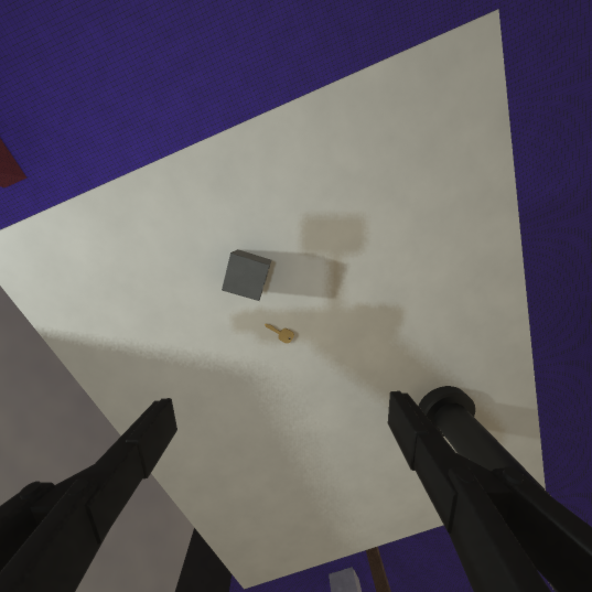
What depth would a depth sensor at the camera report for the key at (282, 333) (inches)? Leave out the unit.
13.8

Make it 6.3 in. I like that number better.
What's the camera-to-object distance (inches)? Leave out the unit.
13.8

